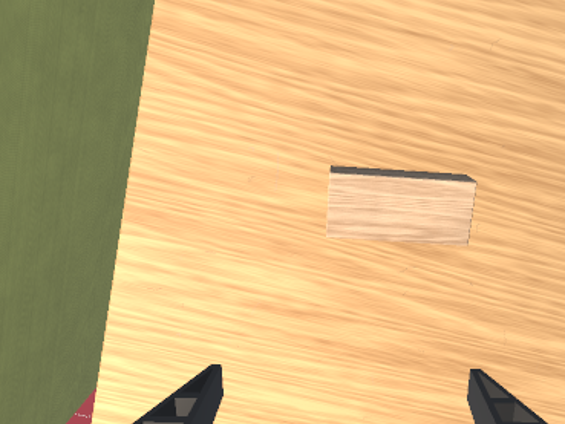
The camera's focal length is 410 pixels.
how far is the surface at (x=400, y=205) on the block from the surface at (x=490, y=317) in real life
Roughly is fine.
Roughly 12 centimeters.

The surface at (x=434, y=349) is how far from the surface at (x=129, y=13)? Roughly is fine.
approx 87 centimeters

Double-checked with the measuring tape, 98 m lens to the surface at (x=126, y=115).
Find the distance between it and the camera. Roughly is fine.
About 98 centimeters, going by the photo. Is 98 m a typo?

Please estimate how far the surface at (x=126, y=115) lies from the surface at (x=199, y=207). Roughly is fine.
approx 79 centimeters

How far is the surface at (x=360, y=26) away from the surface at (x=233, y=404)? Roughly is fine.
I get 28 centimeters.

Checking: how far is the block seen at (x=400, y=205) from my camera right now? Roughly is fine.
24 centimeters, roughly.

